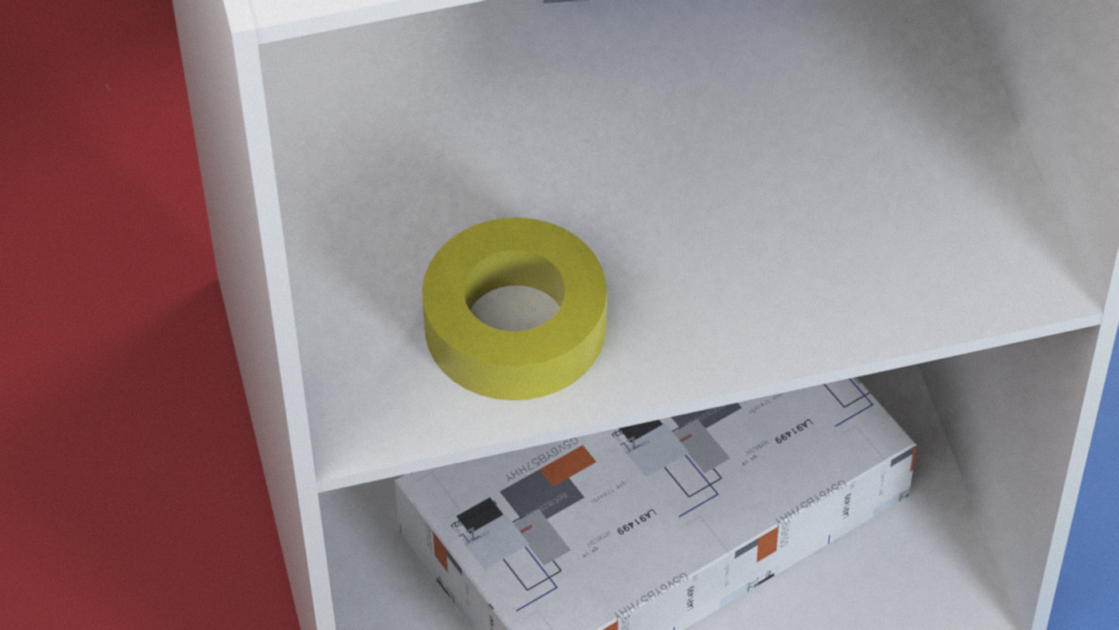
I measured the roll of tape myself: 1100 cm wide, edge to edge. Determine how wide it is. Roughly 5.8 cm. The 1100 cm figure must have the wrong number or unit.
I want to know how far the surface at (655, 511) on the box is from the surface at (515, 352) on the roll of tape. 20.9 cm.
